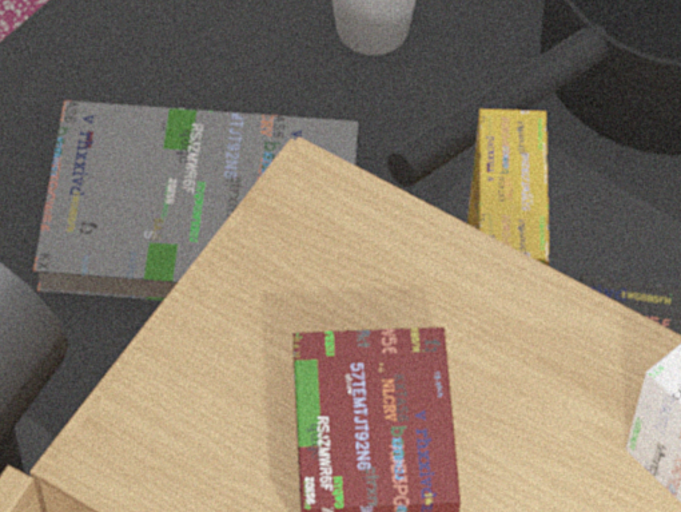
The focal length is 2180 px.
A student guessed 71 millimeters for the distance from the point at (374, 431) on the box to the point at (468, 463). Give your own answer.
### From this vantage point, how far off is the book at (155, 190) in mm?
1319

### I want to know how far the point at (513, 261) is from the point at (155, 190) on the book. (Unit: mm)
317

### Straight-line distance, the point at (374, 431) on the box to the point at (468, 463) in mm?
52

